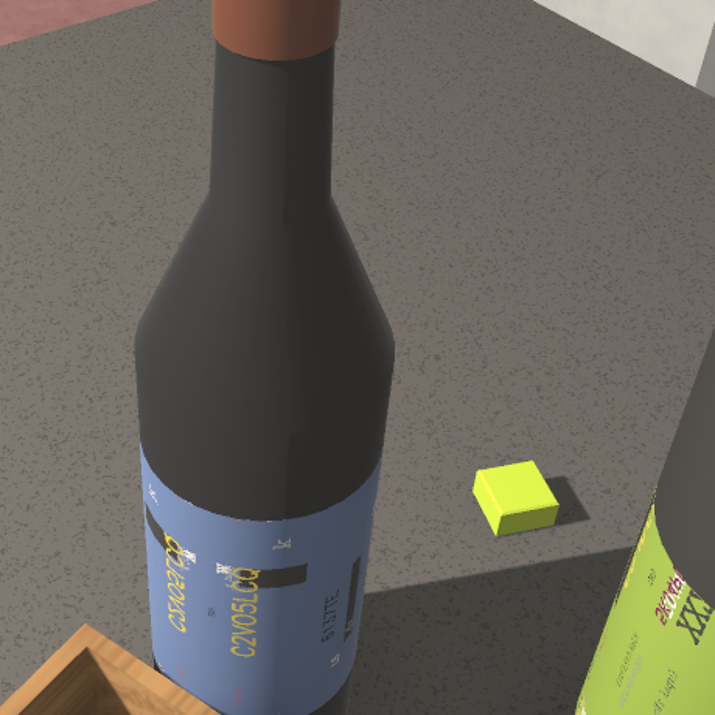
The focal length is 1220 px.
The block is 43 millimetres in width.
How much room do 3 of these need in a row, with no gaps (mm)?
It works out to 129 millimetres.
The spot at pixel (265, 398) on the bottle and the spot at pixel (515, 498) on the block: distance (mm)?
I get 341 millimetres.
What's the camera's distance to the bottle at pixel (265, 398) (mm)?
The depth is 446 millimetres.
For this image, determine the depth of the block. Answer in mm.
Depth: 740 millimetres.
